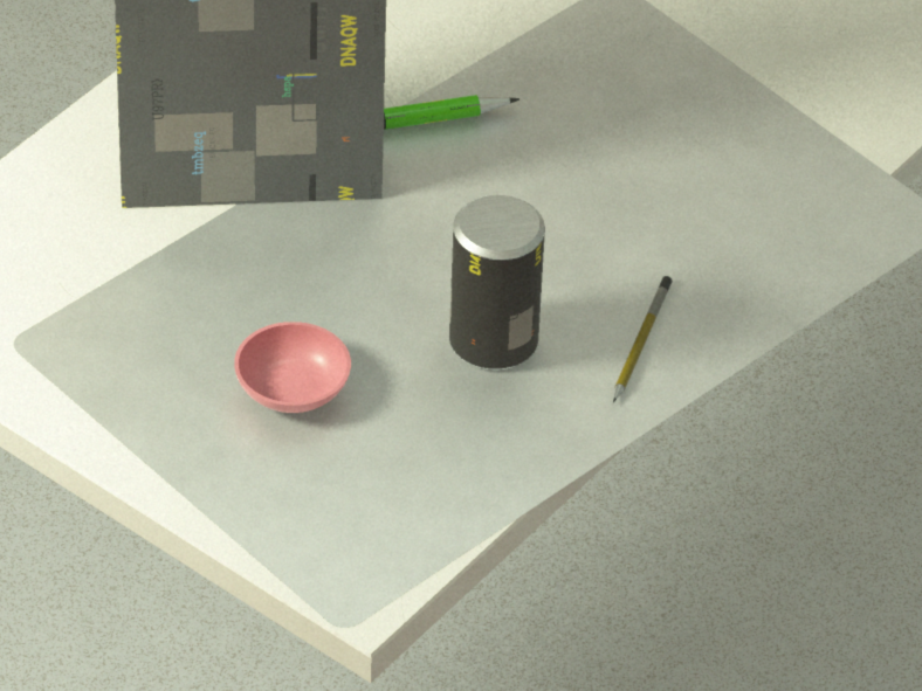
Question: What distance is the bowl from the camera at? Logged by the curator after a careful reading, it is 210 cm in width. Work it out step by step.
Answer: 210 cm can't be right, so I'll go by the picture.
True size ≈ 8.4 cm
Endpoints: (234, 367), (350, 367)
Size in pixels = 350 - 234 = 116 px
Focal length ≈ 4510 px
Distance from the camera = focal length * true size / size in pixels = 4510 * 8.4 / 116 = 326.6 cm
